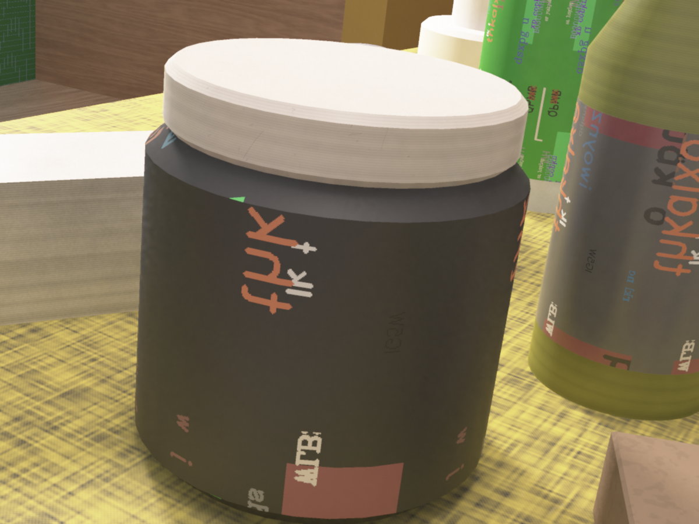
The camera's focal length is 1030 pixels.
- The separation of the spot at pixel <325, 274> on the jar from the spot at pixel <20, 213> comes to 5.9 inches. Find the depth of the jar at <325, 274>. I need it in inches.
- 9.3 inches
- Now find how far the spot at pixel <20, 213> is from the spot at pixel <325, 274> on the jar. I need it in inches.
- 5.9 inches
